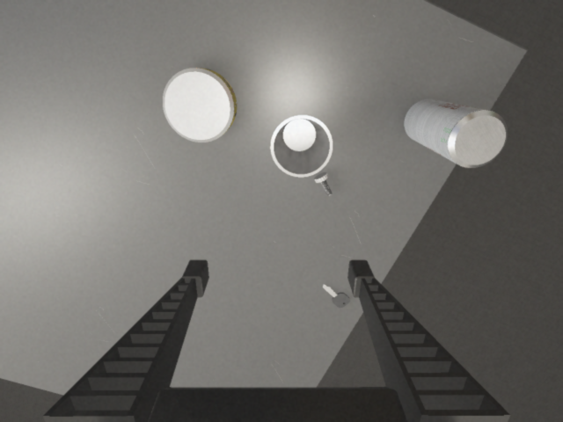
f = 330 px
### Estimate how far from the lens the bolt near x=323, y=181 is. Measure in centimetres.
44.3 centimeters

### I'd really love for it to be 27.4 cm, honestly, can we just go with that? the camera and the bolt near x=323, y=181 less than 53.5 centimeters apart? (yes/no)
Yes

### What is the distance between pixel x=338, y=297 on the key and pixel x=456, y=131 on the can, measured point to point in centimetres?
32.2 centimeters

